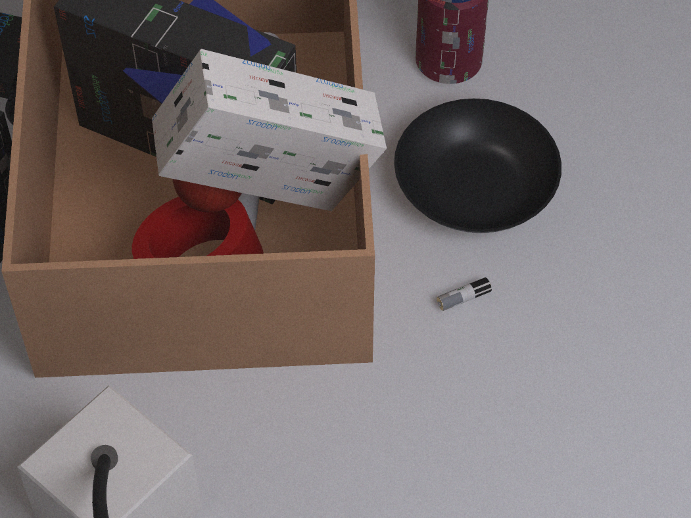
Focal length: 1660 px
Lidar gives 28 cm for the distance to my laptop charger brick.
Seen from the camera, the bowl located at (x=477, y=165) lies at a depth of 160 cm.
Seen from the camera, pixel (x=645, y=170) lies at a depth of 160 cm.
